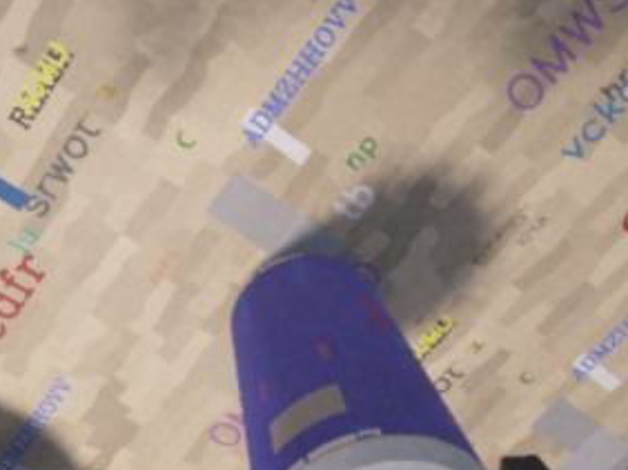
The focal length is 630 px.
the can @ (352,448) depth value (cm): 15.8
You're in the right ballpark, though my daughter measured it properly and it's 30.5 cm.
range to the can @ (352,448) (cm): 30.5
